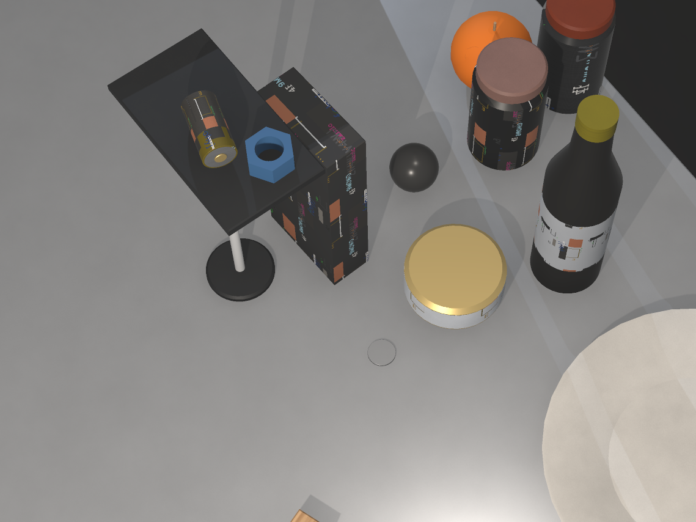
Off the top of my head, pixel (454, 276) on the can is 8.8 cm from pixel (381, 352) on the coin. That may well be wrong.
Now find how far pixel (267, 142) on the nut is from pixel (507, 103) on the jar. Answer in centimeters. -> Just about 25.4 centimetres.
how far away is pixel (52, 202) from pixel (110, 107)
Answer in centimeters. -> ~10.7 centimetres
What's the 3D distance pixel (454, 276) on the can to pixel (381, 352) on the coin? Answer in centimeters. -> approx 8.7 centimetres
